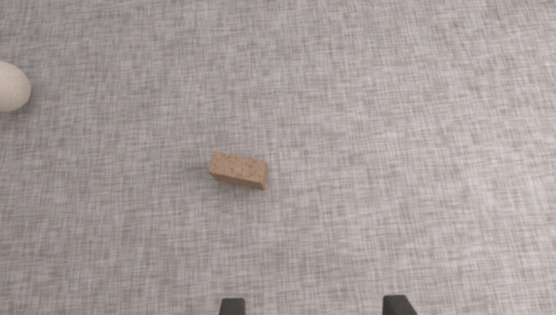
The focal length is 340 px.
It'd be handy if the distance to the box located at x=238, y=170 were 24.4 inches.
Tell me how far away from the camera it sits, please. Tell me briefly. Maybe 15.4 inches.
